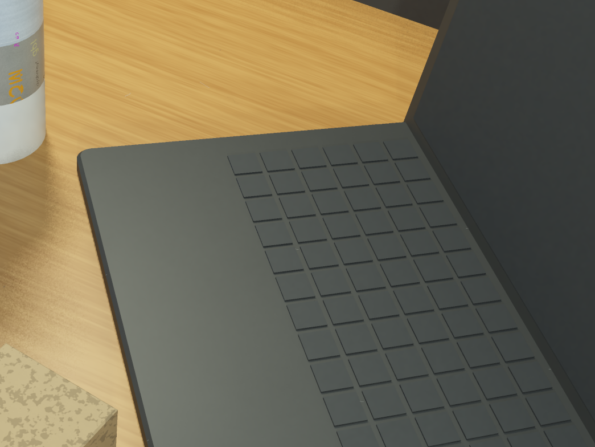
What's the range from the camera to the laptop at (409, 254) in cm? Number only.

56.3

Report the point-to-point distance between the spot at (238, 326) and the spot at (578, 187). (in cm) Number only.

17.2

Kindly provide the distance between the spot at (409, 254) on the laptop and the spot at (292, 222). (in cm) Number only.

6.4

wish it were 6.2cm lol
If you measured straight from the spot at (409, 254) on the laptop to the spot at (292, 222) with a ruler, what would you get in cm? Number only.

6.4

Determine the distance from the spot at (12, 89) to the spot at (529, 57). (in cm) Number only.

26.4

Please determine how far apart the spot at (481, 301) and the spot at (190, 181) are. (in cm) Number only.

16.8

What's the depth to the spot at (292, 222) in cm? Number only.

56.7

